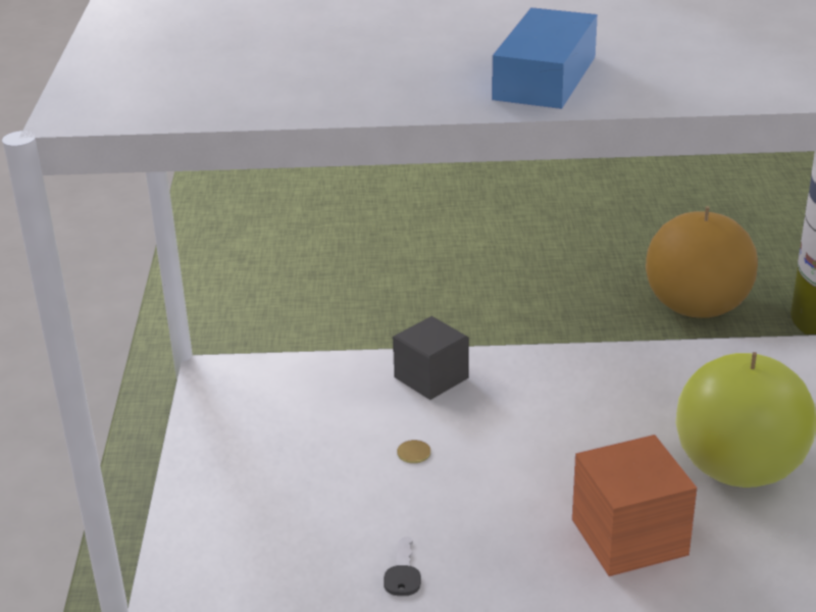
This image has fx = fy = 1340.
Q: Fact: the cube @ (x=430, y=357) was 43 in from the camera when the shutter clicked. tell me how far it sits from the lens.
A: 43 in
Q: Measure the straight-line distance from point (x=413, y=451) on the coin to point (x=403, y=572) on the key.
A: around 5 in
